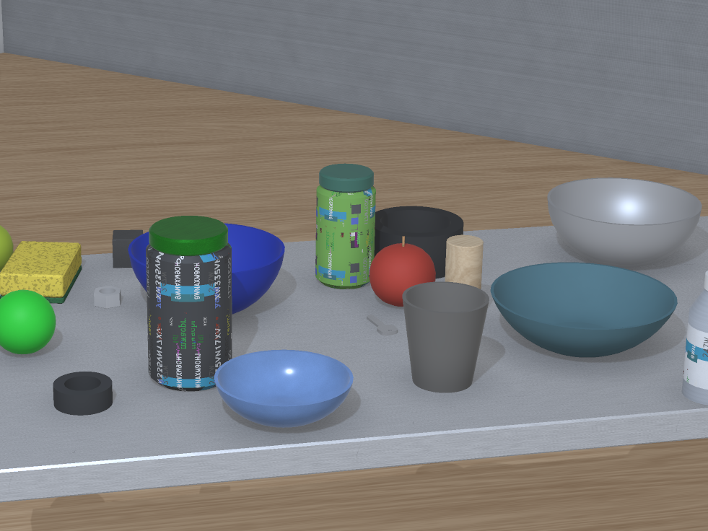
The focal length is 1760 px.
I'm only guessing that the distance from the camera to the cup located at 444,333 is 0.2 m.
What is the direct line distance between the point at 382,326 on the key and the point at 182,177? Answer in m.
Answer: About 2.7 m
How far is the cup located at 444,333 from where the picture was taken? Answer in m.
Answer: About 1.6 m
